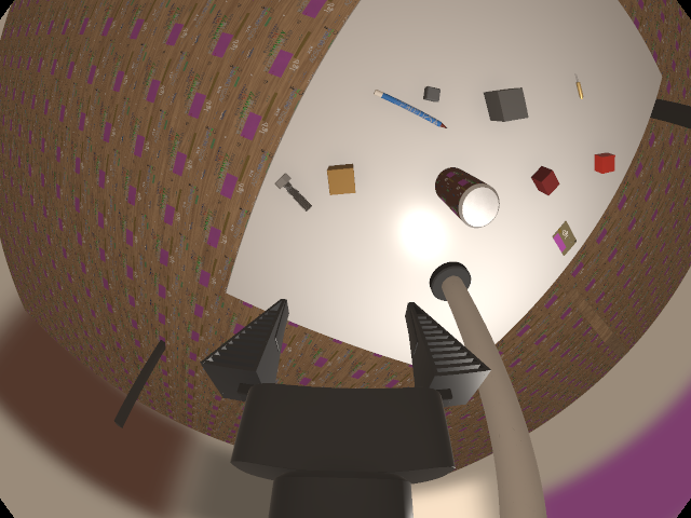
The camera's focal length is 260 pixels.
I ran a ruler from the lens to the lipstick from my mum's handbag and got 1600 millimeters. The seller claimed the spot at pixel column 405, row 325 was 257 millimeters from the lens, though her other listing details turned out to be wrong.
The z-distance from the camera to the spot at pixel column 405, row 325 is 597 millimeters.
